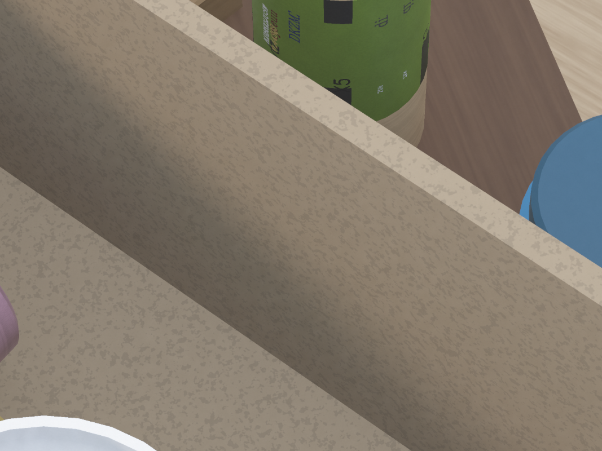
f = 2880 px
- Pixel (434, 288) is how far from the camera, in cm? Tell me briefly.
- Looks like 85.8 centimeters.
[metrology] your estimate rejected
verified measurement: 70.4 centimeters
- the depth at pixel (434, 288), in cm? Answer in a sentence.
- You said it's 70.4 centimeters.
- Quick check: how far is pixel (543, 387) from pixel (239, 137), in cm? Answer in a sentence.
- It comes to 9.7 centimeters.
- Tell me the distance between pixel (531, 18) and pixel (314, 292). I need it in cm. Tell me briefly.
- Straight line: 15 centimeters.
